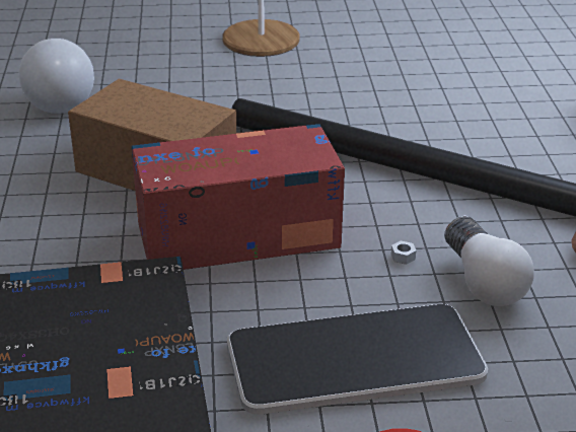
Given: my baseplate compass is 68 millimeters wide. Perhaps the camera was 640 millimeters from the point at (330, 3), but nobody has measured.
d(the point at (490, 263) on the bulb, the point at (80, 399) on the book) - 282 millimeters
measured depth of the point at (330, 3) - 1175 millimeters
